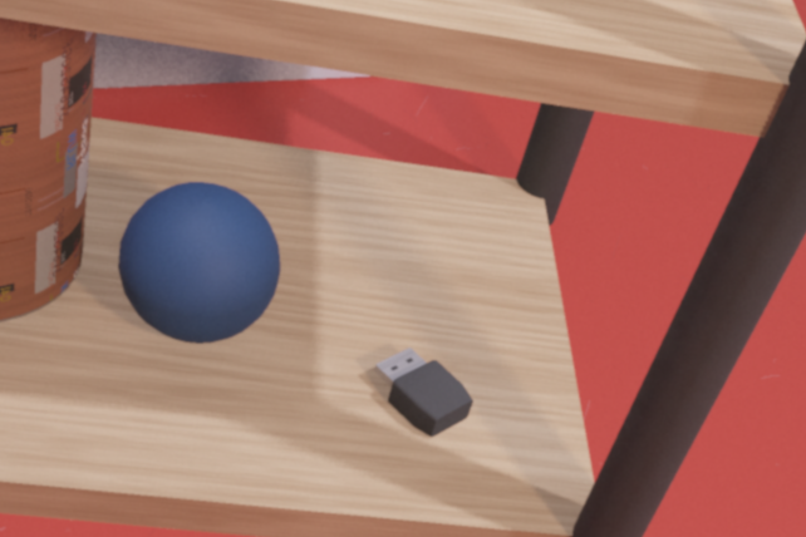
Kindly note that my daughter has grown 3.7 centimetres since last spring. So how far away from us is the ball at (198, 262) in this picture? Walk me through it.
Actual size ≈ 4.4 cm
Edges: (118, 262), (279, 262)
Apparent size = 279 - 118 = 161 px
Focal length ≈ 1430 px
Depth = focal length · actual size / apparent size = 1430 · 4.4 / 161 = 39.1 cm
